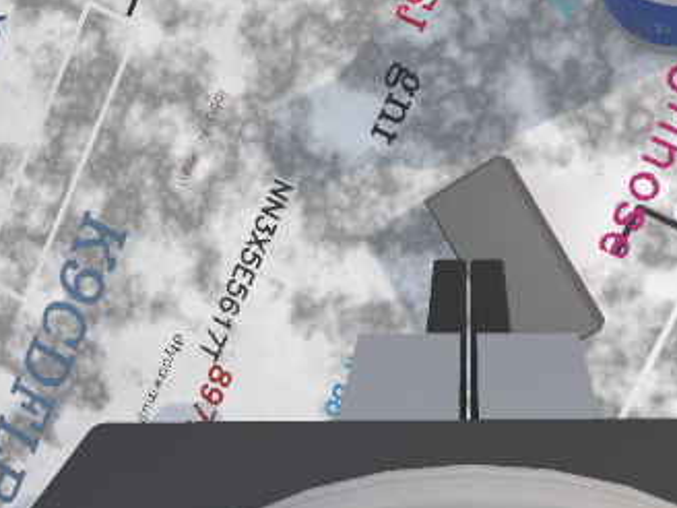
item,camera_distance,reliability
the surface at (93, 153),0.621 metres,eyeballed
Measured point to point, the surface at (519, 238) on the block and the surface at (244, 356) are 0.122 metres apart.
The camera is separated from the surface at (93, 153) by 0.328 metres.
